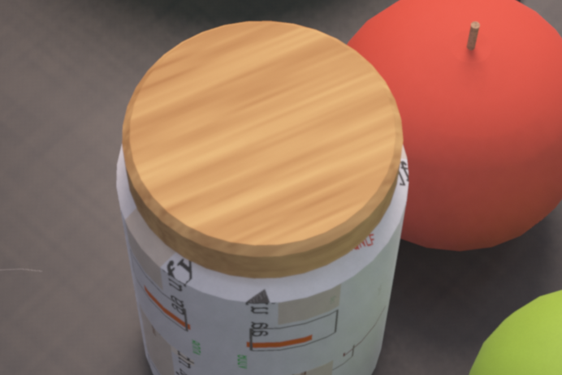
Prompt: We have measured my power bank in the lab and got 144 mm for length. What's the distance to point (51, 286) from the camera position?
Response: 450 mm

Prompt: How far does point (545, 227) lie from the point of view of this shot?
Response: 462 mm

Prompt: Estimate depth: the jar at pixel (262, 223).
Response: 330 mm

